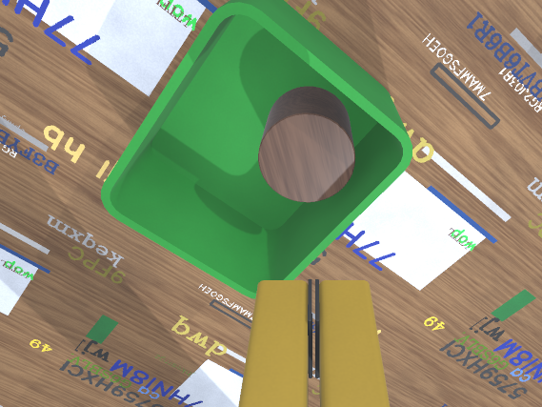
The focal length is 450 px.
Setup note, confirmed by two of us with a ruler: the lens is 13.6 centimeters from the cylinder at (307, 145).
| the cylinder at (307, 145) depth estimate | 13.6 centimeters |
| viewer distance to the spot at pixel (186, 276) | 20.6 centimeters |
